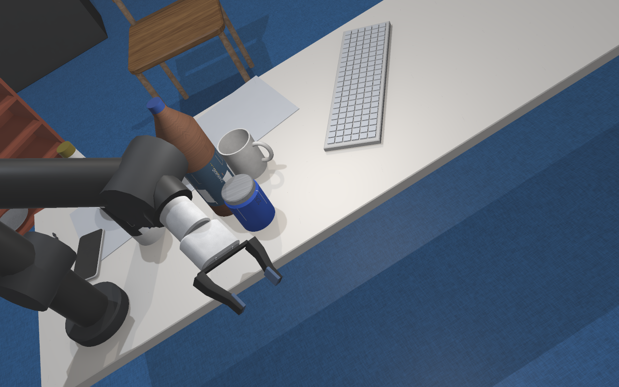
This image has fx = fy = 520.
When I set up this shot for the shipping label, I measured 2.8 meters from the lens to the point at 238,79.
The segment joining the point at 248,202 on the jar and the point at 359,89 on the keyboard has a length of 0.446 meters.
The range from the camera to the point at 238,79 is 2.8 meters.
